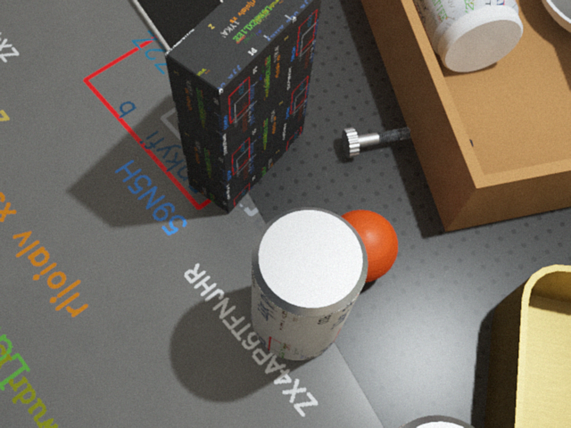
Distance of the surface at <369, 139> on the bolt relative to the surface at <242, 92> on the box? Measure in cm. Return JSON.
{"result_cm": 16.7}

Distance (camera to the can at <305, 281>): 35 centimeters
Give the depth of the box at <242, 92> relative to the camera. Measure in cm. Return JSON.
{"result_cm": 37.8}

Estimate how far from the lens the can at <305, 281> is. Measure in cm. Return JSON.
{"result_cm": 35}

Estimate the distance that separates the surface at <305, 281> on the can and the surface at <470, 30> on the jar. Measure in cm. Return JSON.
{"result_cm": 28}

